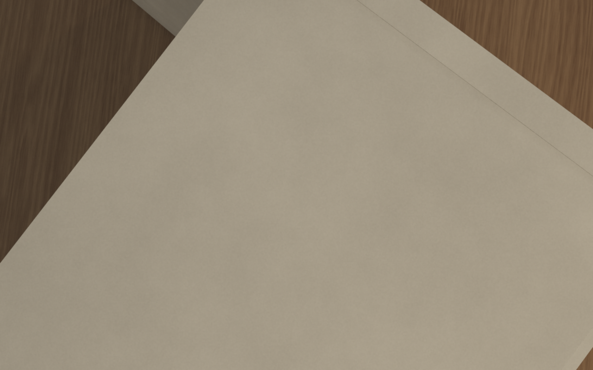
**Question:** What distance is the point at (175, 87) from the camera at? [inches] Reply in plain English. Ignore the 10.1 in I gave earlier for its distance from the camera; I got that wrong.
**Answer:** 8 in from the camera.

